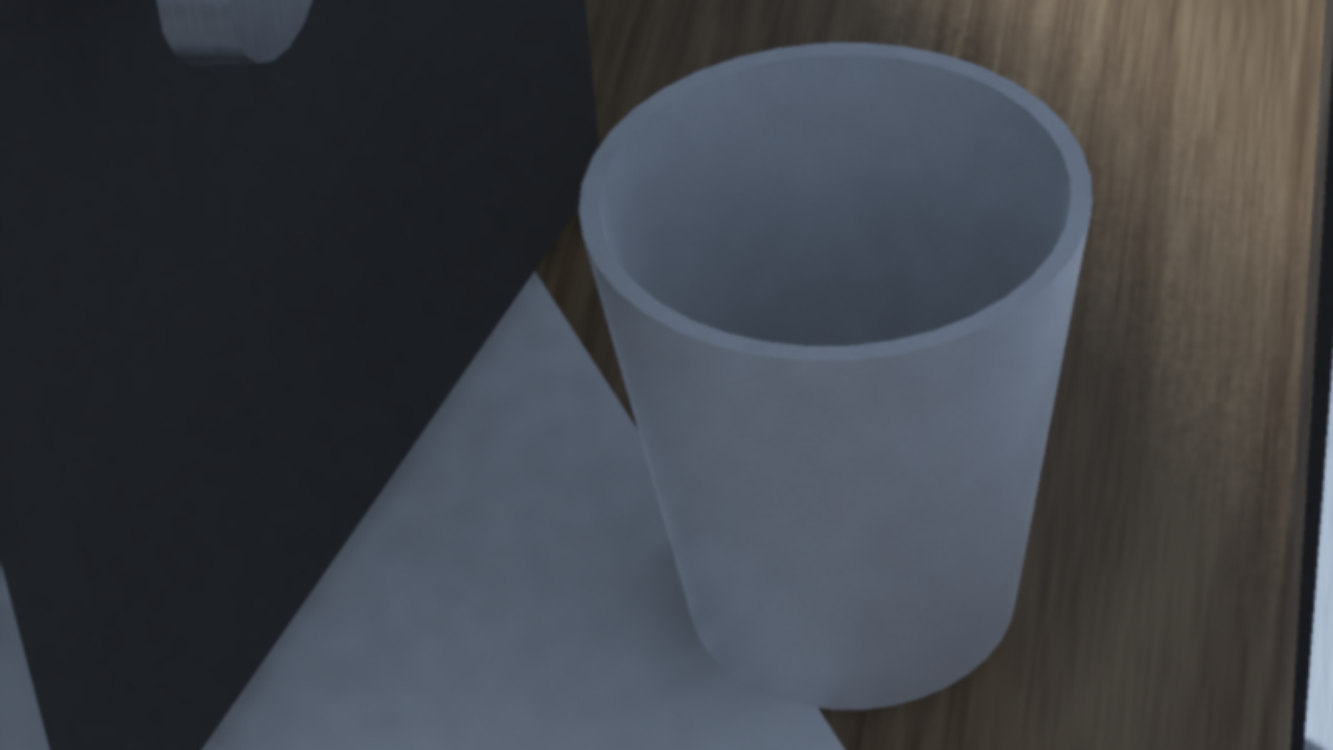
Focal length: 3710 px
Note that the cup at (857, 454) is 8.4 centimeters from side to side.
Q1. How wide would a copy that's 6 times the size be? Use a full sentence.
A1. Going by the figure you gave, it's 50.4 centimeters.

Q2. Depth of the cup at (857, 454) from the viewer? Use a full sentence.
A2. Seen from the camera, the cup at (857, 454) lies at a depth of 66.8 centimeters.

